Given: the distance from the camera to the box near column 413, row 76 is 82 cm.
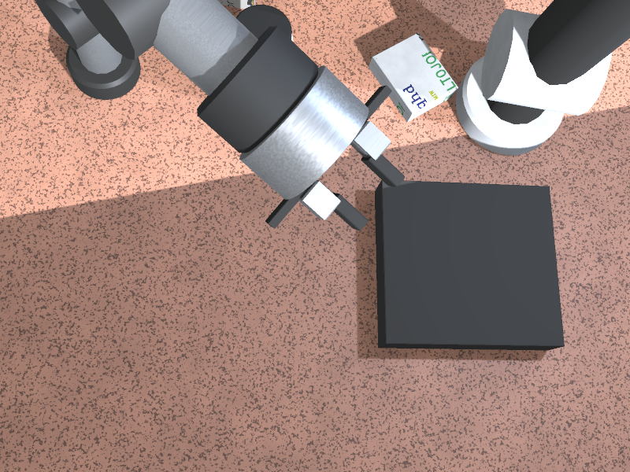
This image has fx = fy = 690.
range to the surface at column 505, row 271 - 75 cm
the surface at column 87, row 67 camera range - 76 cm
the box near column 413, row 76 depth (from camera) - 82 cm
